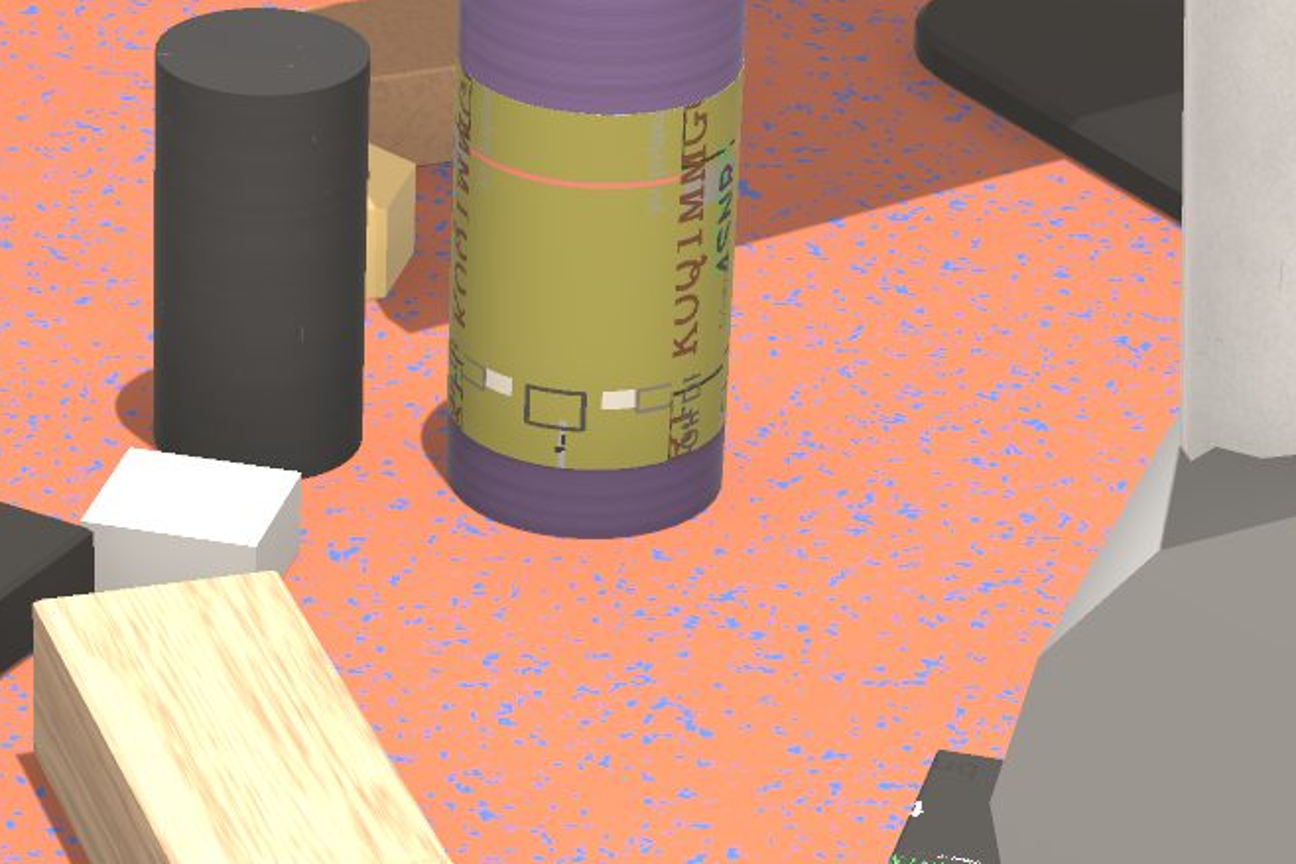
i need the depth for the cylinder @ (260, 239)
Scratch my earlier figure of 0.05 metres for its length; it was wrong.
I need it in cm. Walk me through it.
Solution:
Actual size ≈ 8.8 cm
Endpoints: (261, 8), (261, 465)
Apparent size = 465 - 8 = 457 px
Focal length ≈ 6500 px
Distance = focal length × actual size / apparent size = 6500 × 8.8 / 457 = 125.2 cm
